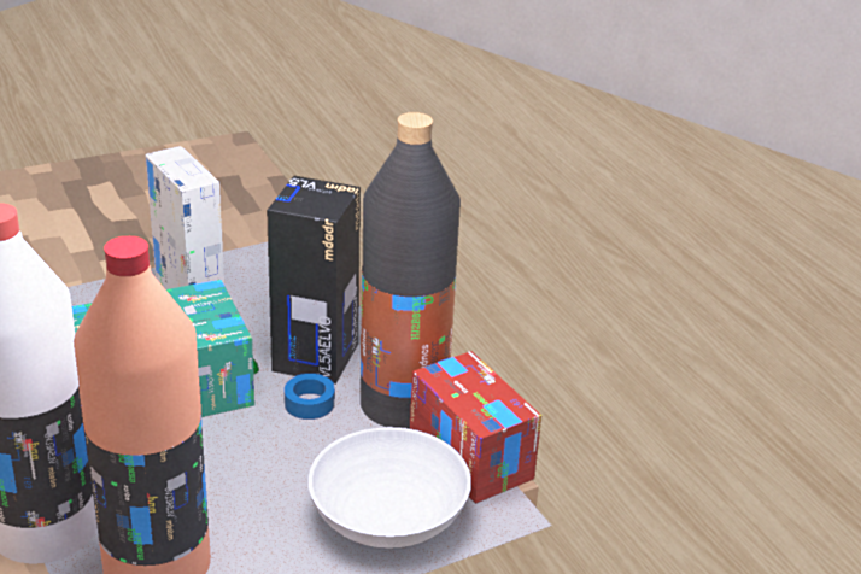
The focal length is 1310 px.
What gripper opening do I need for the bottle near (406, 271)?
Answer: approx. 0.085 meters
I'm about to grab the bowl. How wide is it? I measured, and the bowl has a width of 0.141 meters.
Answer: 0.141 meters
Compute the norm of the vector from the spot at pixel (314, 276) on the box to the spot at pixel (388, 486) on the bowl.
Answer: approx. 0.217 meters
